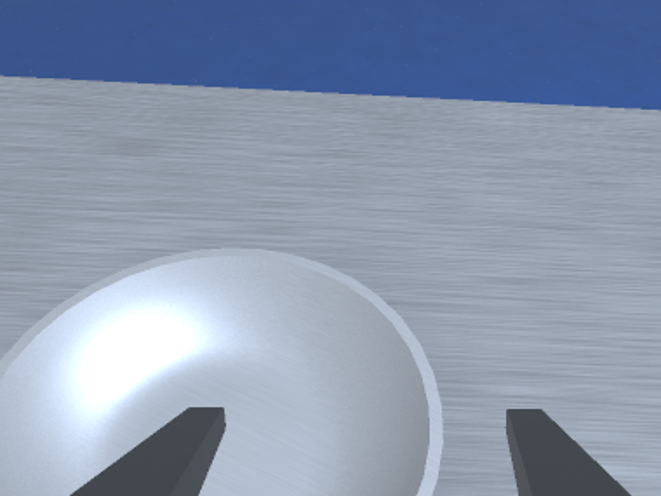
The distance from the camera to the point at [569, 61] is 57.3 in.
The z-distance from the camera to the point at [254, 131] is 10.9 in.
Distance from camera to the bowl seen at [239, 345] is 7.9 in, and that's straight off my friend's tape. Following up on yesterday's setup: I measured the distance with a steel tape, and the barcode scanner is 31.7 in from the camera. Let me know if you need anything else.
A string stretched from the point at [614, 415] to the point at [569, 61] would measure 55 in.
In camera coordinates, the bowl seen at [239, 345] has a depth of 7.9 in.
